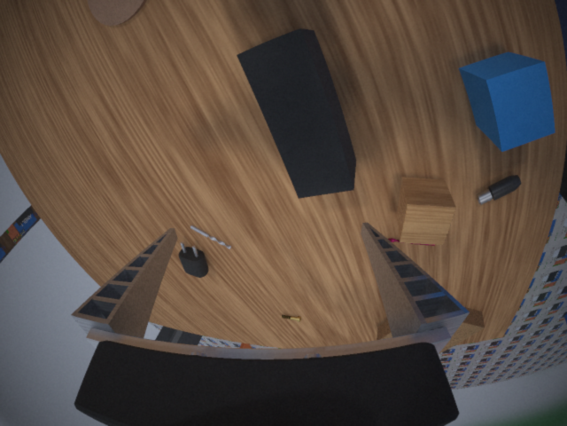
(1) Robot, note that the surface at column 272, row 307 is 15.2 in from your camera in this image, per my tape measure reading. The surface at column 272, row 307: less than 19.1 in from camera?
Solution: Yes
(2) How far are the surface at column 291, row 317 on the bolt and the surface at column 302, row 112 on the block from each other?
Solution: Roughly 13 in
